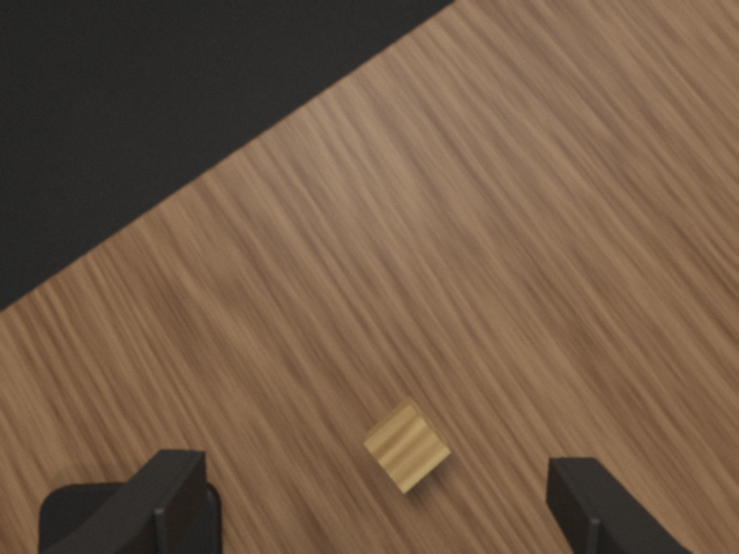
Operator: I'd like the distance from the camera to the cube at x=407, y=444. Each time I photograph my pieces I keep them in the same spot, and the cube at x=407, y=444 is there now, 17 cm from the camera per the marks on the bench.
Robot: Based on your figure, 17 cm.
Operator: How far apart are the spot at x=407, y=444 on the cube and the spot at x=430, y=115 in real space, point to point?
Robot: 14 cm
